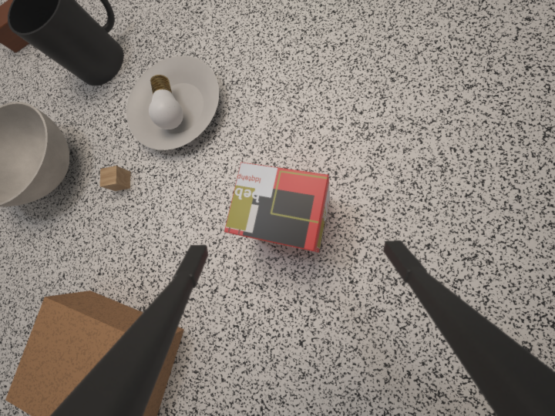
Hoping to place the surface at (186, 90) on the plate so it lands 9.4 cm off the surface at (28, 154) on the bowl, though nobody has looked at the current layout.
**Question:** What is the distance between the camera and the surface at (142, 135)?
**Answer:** About 37.6 cm.

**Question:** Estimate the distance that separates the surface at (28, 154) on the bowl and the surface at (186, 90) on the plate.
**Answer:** The distance is about 28.7 cm.

